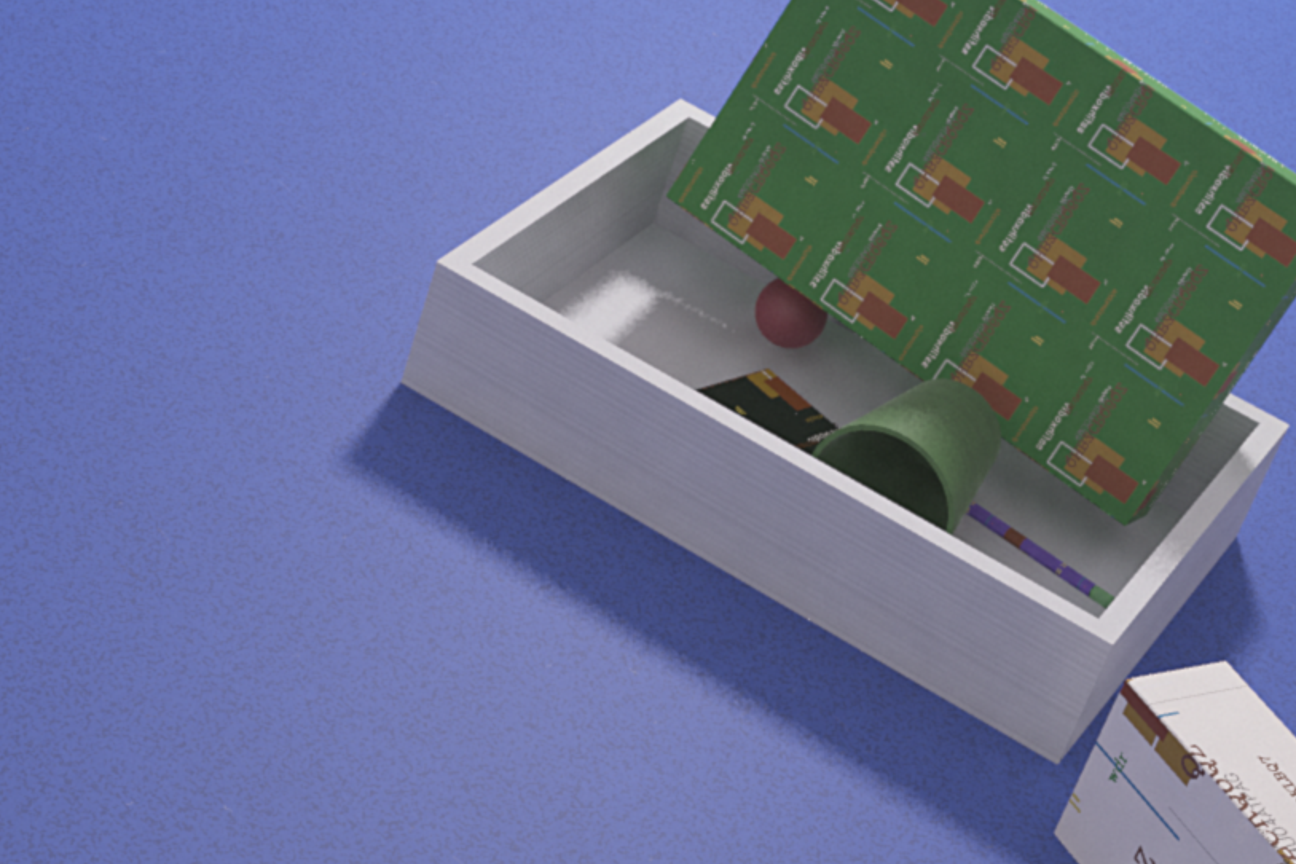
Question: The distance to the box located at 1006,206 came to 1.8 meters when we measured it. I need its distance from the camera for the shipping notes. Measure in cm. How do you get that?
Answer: Depth = 180.0 cm (your figure)
So the depth is 180.0 cm.
